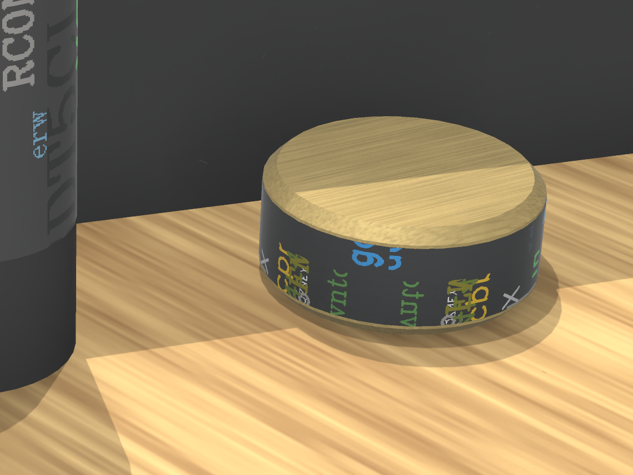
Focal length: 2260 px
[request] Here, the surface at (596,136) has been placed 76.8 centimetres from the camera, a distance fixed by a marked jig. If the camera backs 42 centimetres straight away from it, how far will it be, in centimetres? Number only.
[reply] 118.8
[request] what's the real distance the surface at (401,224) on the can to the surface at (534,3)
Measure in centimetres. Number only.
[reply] 12.9
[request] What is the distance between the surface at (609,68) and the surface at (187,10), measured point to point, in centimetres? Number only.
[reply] 15.4
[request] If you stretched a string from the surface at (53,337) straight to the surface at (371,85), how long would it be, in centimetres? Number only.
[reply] 15.8
